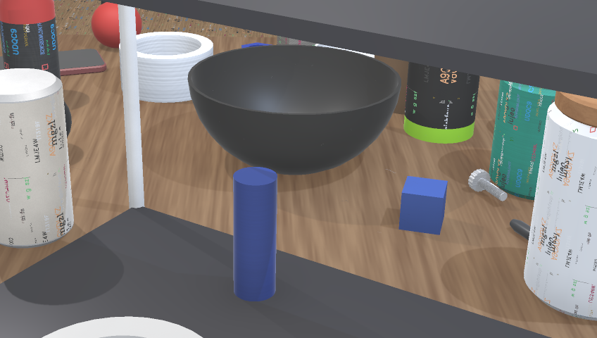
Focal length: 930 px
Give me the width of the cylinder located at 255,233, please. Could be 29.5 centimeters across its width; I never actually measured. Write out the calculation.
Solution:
Distance ≈ 61.4 cm
Edges: (233, 234), (276, 234)
Size in the image = 276 - 233 = 43 px
Physical size = distance · size in the image / focal length = 61.4 · 43 / 930 = 2.8 cm
